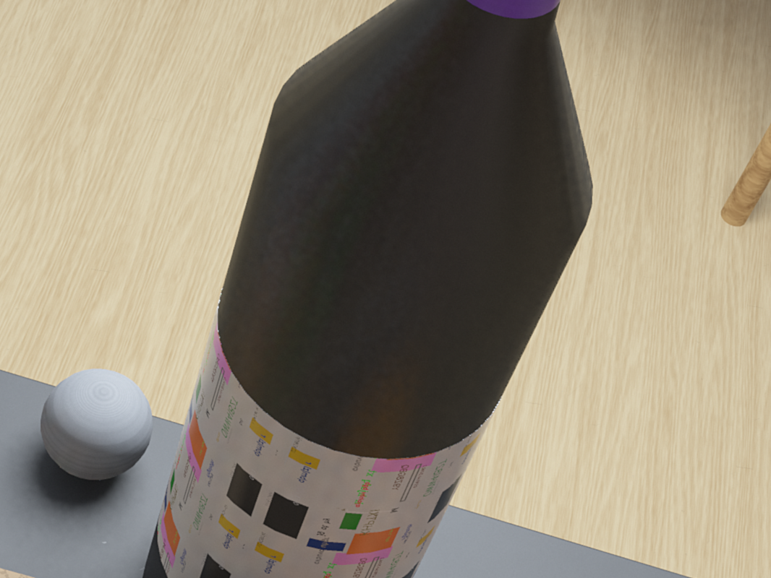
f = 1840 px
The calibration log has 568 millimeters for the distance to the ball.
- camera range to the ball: 568 millimeters
